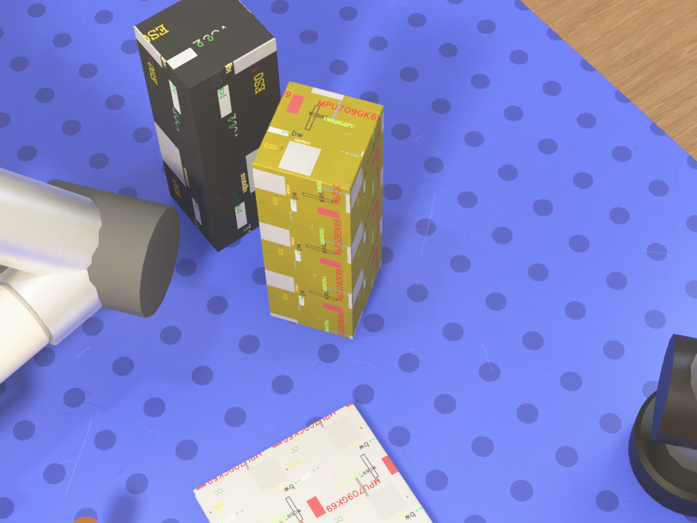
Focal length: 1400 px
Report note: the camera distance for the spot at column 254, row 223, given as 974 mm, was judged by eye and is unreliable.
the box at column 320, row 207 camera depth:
951 mm.
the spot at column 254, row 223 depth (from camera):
1148 mm.
